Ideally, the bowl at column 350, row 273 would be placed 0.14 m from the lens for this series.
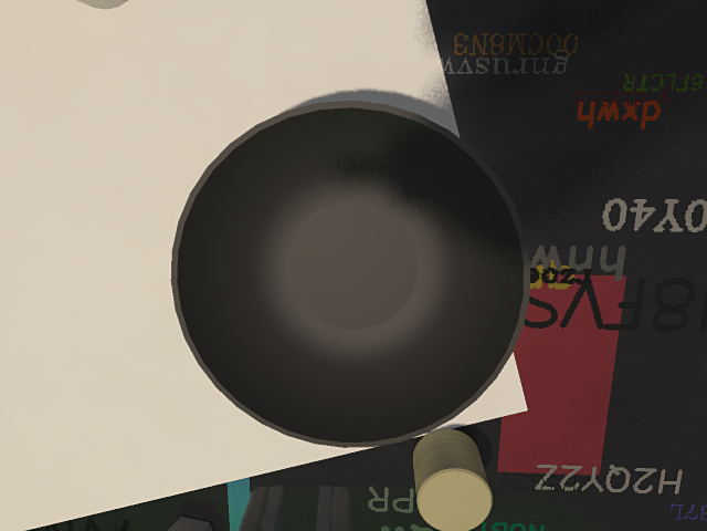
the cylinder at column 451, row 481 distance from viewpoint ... 0.285 m.
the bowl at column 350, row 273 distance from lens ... 0.298 m.
